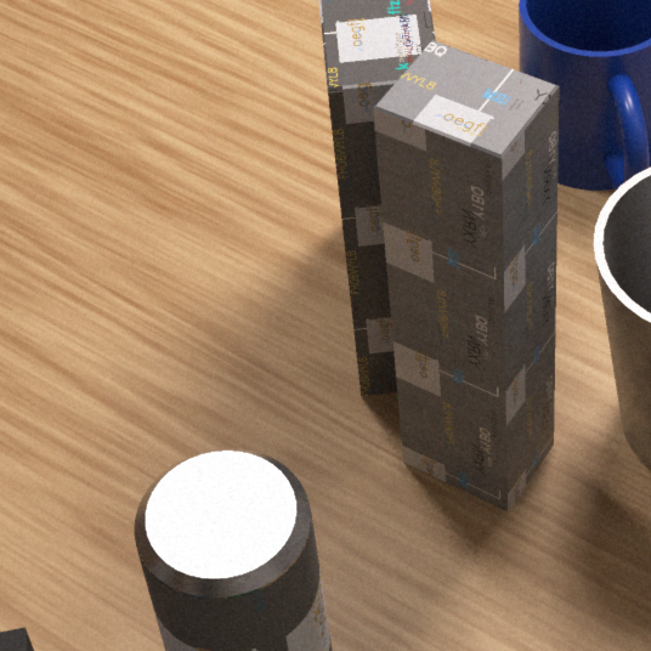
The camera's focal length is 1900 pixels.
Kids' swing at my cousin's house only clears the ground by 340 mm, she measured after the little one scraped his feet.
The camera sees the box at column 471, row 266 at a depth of 620 mm.
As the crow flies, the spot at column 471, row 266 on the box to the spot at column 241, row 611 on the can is 140 mm.
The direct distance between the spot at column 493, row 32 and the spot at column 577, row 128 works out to 114 mm.
